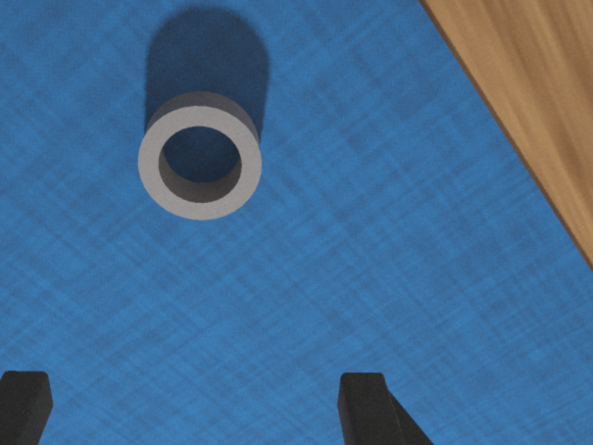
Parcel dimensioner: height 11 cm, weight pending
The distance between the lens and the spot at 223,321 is 28 cm.
